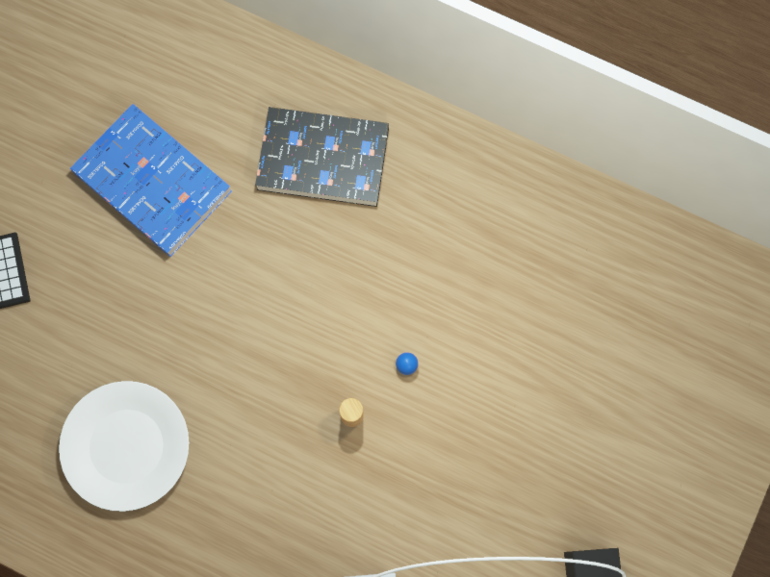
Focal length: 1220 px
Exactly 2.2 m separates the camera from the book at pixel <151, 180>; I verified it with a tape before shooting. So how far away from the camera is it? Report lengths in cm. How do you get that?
Distance from the camera = 220.0 cm, as given
So the depth is 220.0 cm.
